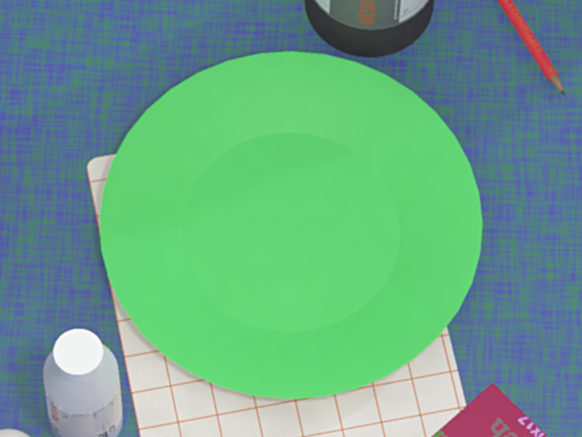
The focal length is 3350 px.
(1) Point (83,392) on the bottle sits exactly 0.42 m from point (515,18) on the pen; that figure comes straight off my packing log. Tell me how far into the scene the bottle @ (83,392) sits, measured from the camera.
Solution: 2.05 m
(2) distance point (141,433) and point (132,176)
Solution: 0.17 m
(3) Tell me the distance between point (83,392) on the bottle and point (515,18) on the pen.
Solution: 0.42 m
